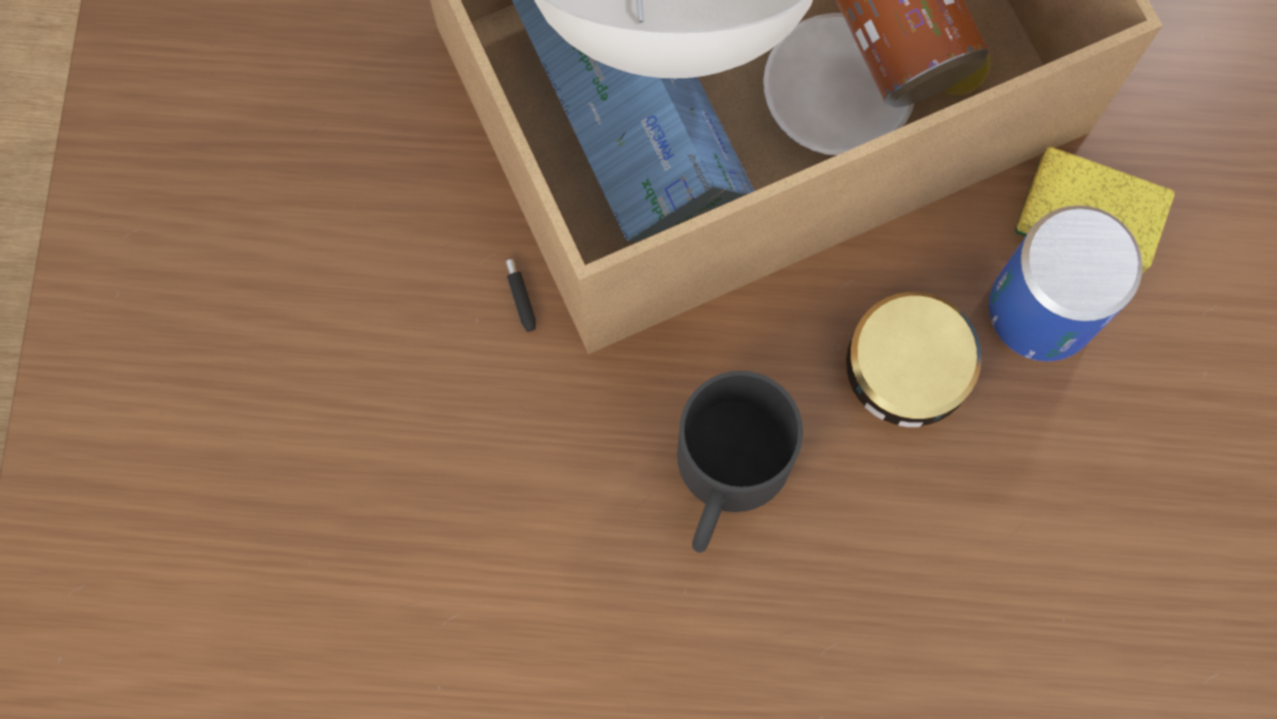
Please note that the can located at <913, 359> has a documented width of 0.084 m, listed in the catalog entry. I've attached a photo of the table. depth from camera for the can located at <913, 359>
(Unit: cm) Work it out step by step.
Real size ~ 8.4 cm (as stated)
Edges: (855, 330), (972, 389)
Size in the image = sqrt((972 - 855)**2 + (389 - 330)**2) = 131 px
Focal length ~ 1690 px
Distance = focal length * real size / size in the image = 1690 * 8.4 / 131 = 108.4 cm
